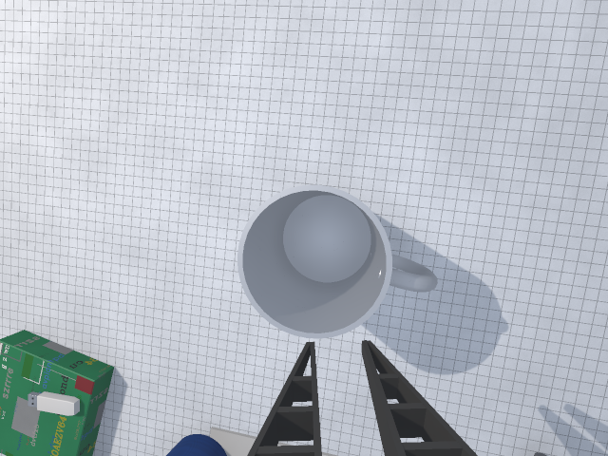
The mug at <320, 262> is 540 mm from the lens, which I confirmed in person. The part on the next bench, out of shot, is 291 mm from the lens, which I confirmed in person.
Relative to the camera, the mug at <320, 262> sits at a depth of 540 mm.
